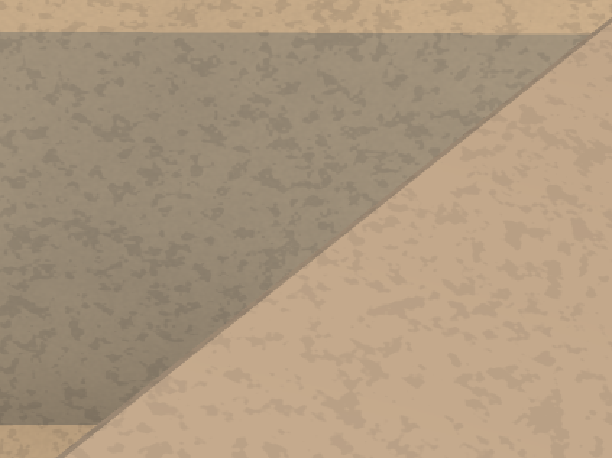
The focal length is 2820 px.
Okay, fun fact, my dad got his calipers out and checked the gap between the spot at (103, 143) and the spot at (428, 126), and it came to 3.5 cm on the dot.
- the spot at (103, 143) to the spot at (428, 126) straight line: 3.5 cm
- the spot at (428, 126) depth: 30.1 cm
